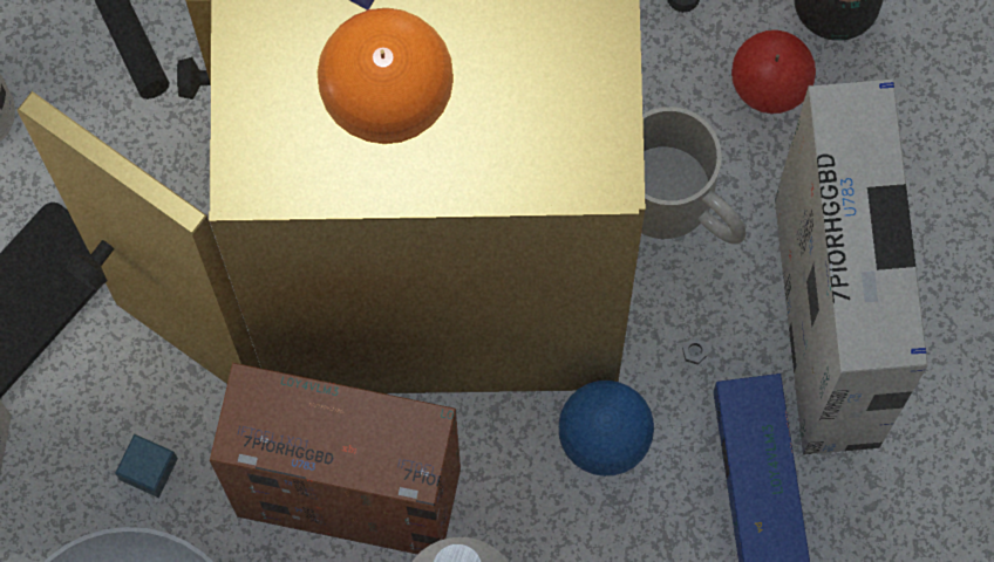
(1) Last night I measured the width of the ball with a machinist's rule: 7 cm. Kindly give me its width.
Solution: 7 cm
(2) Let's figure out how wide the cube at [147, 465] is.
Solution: 4 cm
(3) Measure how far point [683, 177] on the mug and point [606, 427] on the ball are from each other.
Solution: 23 cm
